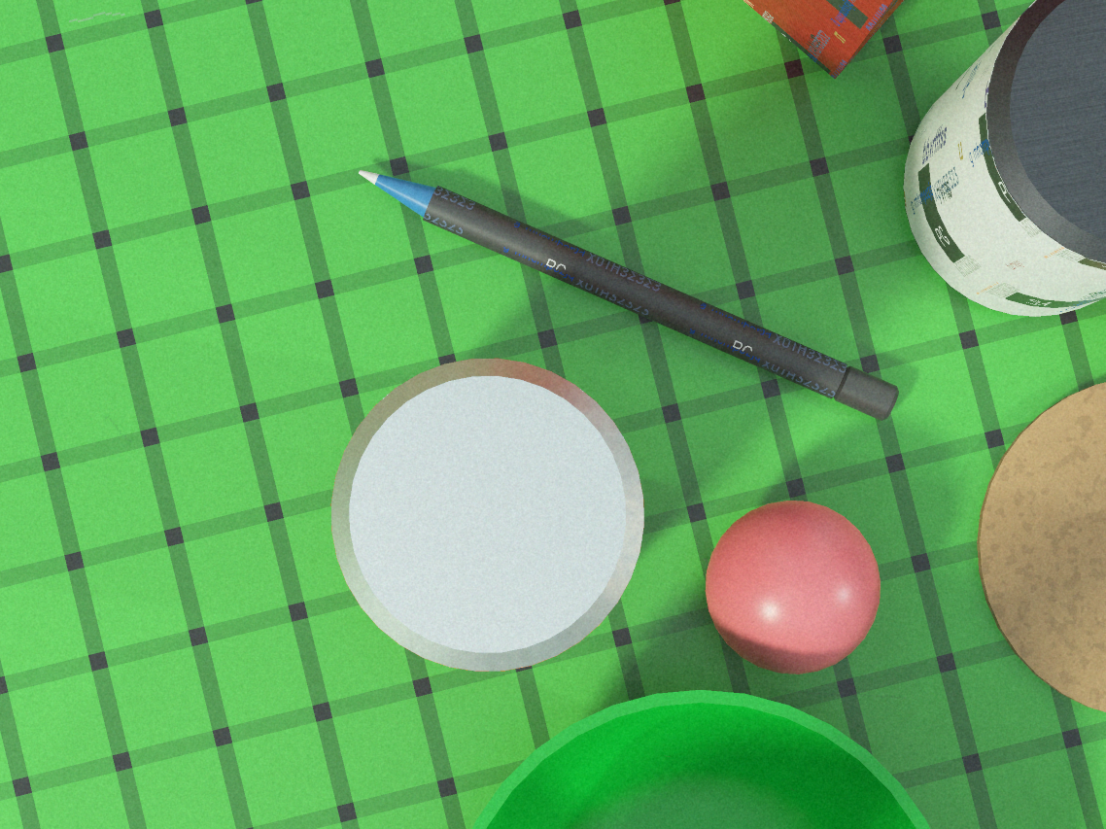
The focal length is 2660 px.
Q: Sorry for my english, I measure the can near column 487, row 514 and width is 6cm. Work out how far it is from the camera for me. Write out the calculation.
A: Real size = 6.0 cm (from the question)
Opposite edges: (331, 515), (643, 515)
Size in pixels = 643 - 331 = 312 px
Depth = focal length * real size / size in pixels = 2660 * 6.0 / 312 = 51.2 cm
